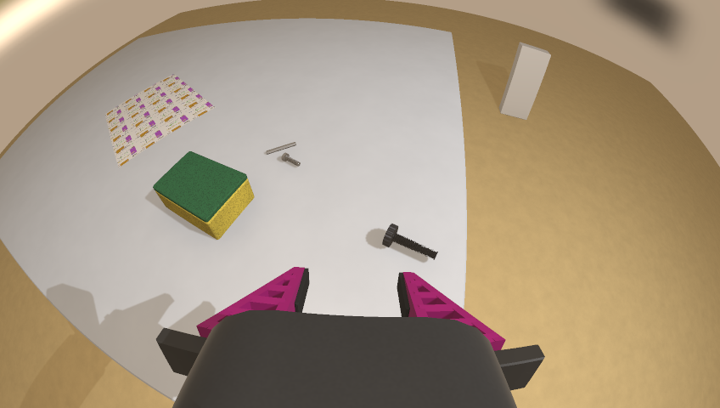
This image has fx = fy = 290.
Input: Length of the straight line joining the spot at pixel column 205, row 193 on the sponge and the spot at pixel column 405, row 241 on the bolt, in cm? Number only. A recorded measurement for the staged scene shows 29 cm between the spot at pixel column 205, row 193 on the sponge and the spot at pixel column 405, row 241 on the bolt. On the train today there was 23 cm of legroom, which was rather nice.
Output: 29
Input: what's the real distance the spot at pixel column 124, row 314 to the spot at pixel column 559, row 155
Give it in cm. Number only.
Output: 247
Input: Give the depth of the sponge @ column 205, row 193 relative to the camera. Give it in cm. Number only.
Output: 38.2
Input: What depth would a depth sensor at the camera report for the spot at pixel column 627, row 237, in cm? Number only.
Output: 136.4
